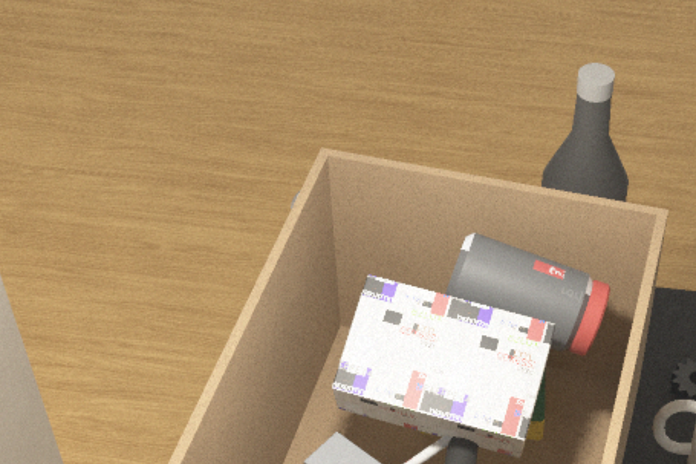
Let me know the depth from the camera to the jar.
Approximately 111.2 cm.
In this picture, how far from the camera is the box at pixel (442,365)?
Approximately 107.7 cm.
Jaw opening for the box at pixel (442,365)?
Approximately 10.7 cm.
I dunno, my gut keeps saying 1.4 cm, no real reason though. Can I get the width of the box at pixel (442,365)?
Approximately 10.7 cm.
